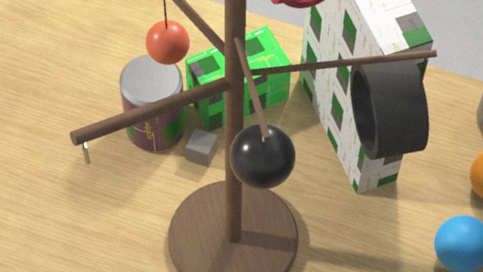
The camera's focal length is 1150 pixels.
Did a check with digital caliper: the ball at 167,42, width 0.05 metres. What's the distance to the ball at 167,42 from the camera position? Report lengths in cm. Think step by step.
Actual size ≈ 5.0 cm, as given
Endpoints: (145, 42), (189, 42)
Apparent size = 189 − 145 = 44 px
Distance = focal length × actual size / apparent size = 1150 × 5.0 / 44 = 130.7 cm
